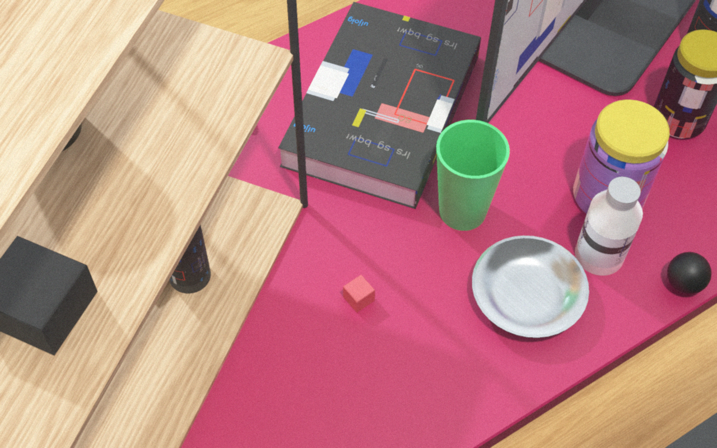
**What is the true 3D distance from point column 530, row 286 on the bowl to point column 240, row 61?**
14.8 inches

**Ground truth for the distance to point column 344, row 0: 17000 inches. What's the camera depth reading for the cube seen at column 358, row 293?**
41.2 inches

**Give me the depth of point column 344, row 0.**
That 17000 inches doesn't fit this picture. I'd estimate 97.8 inches.

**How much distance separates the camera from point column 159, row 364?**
40.2 inches

